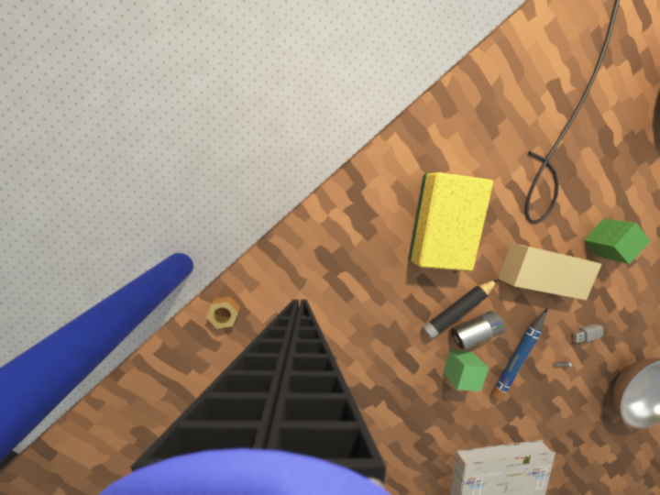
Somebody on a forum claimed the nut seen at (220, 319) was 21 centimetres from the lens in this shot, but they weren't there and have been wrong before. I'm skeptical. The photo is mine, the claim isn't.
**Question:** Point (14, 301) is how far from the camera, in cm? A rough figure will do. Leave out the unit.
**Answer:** 95

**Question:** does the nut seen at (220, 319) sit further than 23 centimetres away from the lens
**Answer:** Yes

